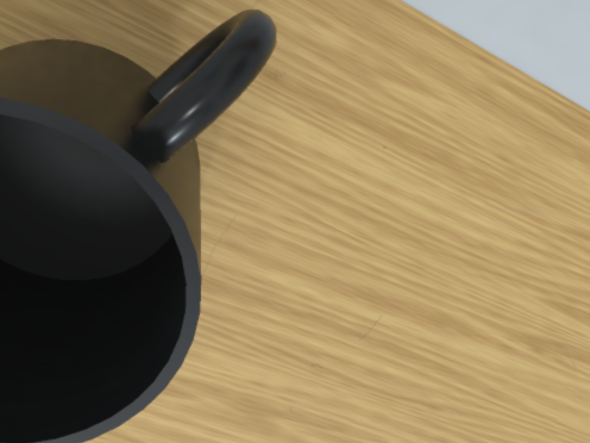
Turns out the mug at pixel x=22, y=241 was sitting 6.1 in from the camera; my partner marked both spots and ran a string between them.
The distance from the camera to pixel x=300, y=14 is 5.8 in.
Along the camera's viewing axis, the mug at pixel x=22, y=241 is 6.1 in out.
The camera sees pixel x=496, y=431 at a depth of 8 in.
